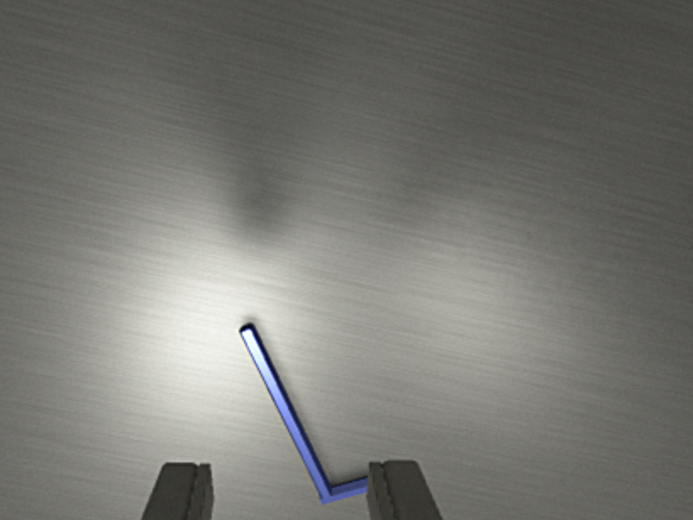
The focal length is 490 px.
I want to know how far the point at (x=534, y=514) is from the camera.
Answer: 0.2m
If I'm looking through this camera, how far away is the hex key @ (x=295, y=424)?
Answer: 0.167m
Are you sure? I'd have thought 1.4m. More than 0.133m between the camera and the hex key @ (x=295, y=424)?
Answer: yes
